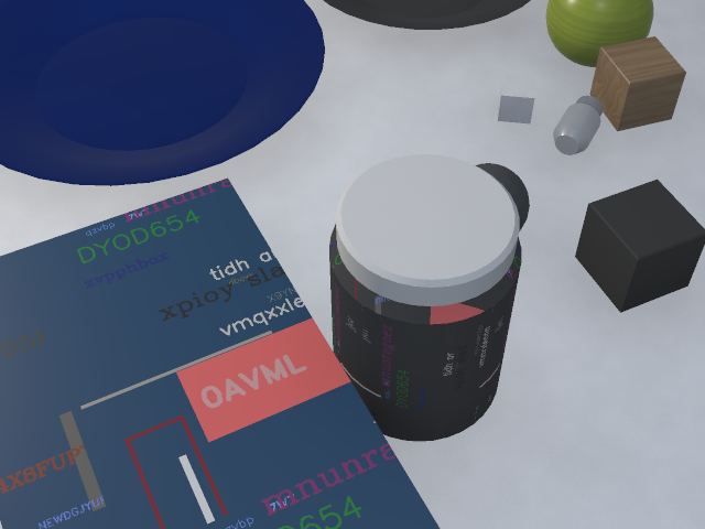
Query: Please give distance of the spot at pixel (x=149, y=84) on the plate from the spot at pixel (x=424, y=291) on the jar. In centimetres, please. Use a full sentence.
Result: A string stretched from the spot at pixel (x=149, y=84) on the plate to the spot at pixel (x=424, y=291) on the jar would measure 31.1 cm.
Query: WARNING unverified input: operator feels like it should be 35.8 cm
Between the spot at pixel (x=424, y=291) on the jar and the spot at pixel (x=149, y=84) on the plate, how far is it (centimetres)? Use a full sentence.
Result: Measured point to point, the spot at pixel (x=149, y=84) on the plate and the spot at pixel (x=424, y=291) on the jar are 31.1 cm apart.
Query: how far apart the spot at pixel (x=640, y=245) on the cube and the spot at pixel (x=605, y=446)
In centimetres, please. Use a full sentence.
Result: From the spot at pixel (x=640, y=245) on the cube to the spot at pixel (x=605, y=446) it is 9.6 cm.
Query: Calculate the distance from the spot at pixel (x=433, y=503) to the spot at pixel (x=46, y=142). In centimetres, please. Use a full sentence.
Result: Between the spot at pixel (x=433, y=503) and the spot at pixel (x=46, y=142), the distance is 30.6 cm.
